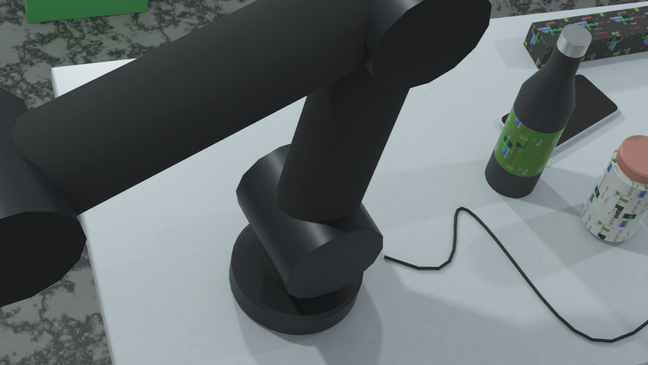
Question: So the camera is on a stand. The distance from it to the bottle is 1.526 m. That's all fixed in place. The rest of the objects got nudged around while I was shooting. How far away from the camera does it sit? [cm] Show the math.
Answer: Distance from the camera ~ 152.6 cm (as stated)
No estimate is needed, so the answer is 152.6 cm.
